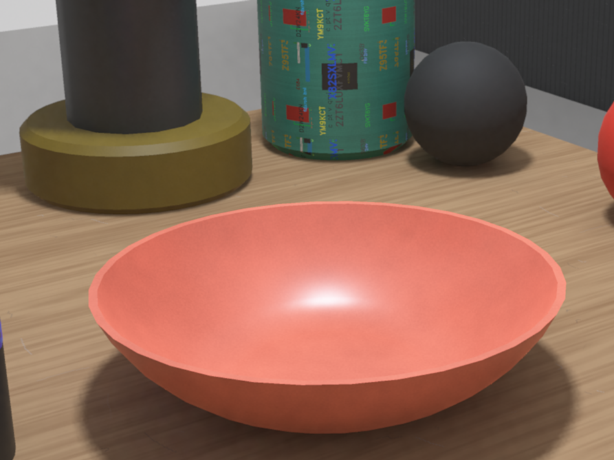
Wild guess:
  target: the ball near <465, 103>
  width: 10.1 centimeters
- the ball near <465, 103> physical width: 6.5 centimeters
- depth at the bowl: 54.9 centimeters
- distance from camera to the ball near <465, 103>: 70.7 centimeters
